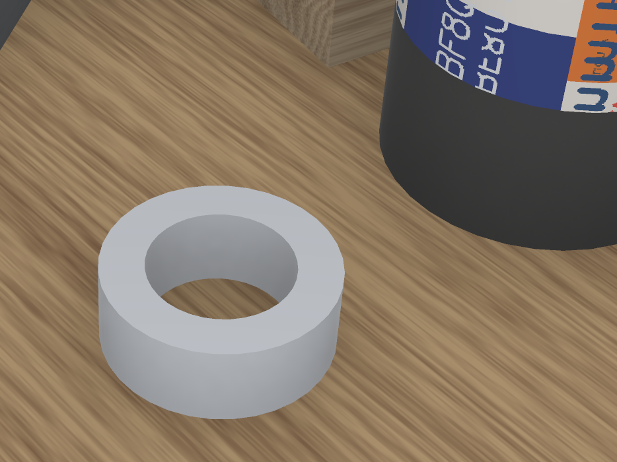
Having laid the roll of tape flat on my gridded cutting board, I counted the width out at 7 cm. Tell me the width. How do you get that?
Actual size ≈ 7.0 cm (as stated)
No estimate is needed, so the answer is 7.0 cm.
